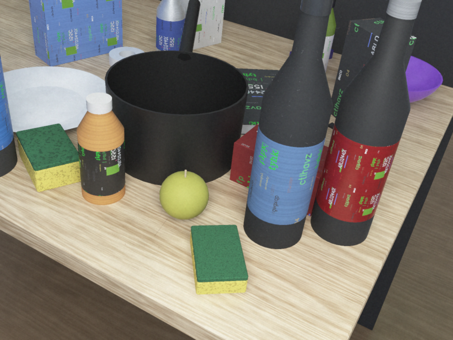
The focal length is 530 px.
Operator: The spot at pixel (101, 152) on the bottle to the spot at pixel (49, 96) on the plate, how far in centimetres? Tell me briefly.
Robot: Estimated: 31.2 centimeters.
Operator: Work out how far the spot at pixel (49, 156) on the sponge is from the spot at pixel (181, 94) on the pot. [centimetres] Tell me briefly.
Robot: 25.6 centimeters or so.
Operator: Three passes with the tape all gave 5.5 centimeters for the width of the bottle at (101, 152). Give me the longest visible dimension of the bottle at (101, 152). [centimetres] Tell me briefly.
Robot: 14.6 centimeters end to end.
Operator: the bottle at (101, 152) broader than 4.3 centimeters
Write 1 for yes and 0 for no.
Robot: 1
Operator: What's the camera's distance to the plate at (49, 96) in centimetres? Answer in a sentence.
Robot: That's 88.7 centimeters.
